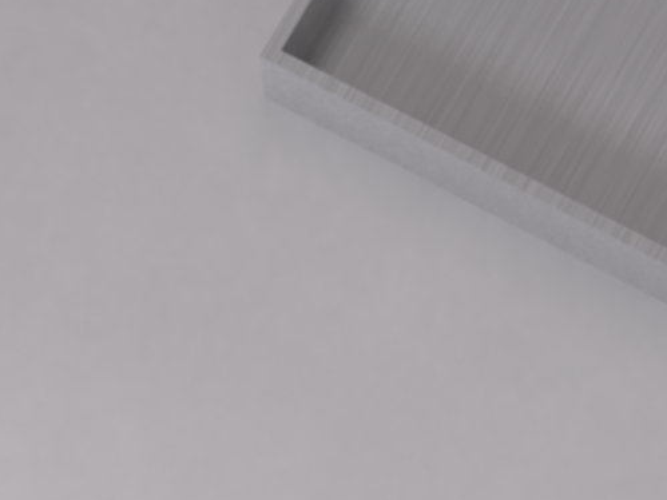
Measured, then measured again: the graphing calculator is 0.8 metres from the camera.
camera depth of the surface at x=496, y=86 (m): 1.7
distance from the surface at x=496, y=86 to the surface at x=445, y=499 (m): 0.1
